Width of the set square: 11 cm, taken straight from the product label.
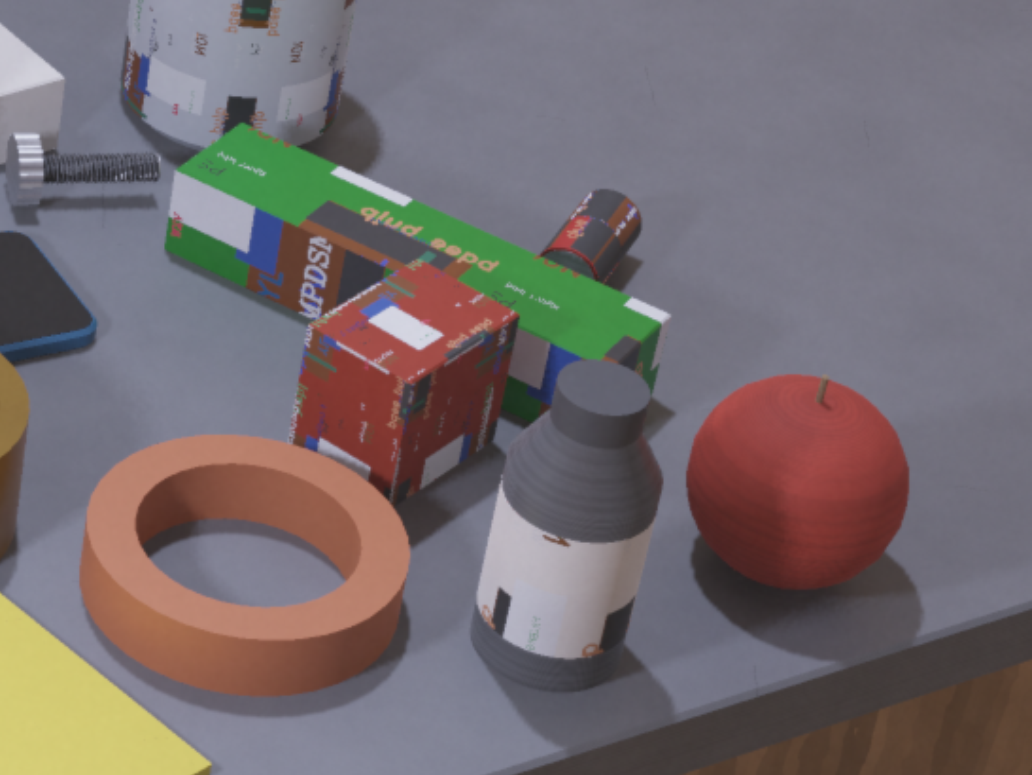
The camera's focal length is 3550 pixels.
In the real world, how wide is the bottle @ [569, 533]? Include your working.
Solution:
Depth ≈ 114.3 cm
Edges: (496, 507), (649, 543)
Size in pixels = √((649 - 496)² + (543 - 507)²) = 157 px
Physical size = depth · size in pixels / focal length = 114.3 · 157 / 3550 = 5.1 cm
